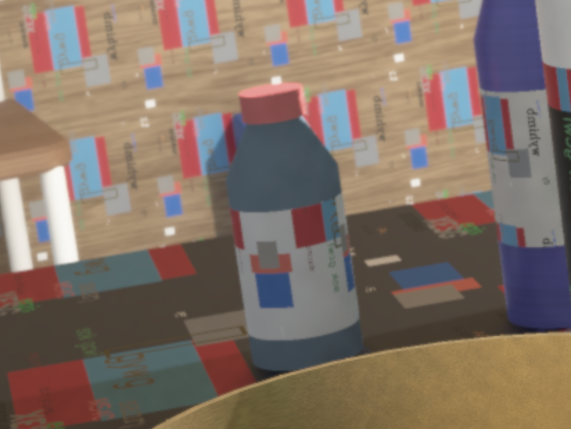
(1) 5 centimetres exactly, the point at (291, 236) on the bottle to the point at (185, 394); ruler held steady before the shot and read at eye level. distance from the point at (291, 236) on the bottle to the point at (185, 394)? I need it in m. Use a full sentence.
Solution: The point at (291, 236) on the bottle and the point at (185, 394) are 0.05 meters apart.
